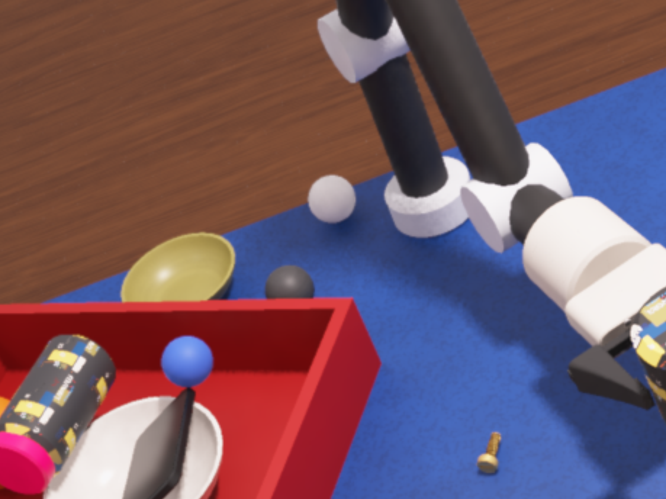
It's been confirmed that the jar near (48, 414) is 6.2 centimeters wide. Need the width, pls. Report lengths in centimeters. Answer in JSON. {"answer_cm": 6.2}
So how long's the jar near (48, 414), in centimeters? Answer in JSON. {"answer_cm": 13.8}
